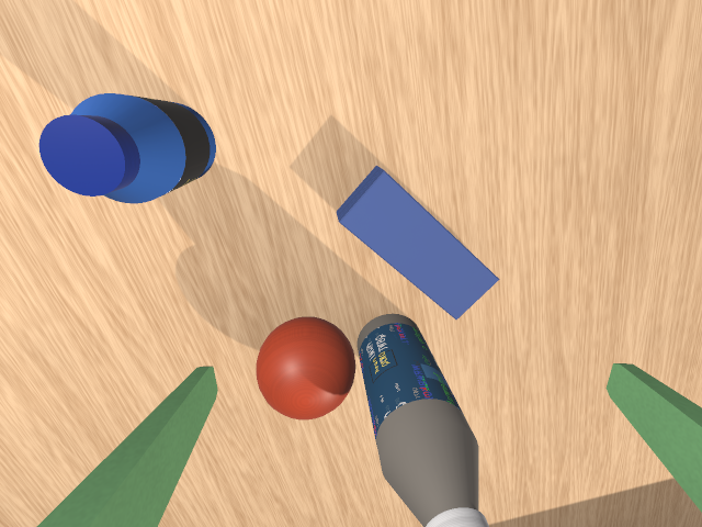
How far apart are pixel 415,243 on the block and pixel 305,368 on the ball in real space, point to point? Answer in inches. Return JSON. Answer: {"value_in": 4}
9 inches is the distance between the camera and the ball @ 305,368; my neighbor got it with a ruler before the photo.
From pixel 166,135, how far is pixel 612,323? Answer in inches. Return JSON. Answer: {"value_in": 15}
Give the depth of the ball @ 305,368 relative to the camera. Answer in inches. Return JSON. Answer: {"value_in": 9}
